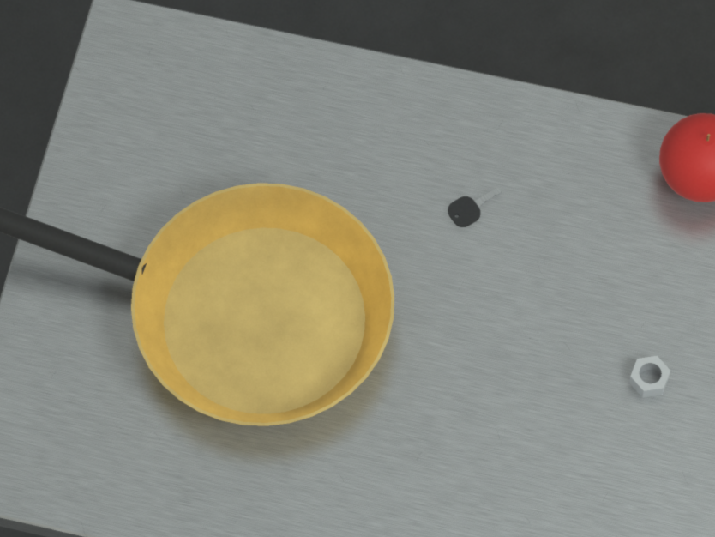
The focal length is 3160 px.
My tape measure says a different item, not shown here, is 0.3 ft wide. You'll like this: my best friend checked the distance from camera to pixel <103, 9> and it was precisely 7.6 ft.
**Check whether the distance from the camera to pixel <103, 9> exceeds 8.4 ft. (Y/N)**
N

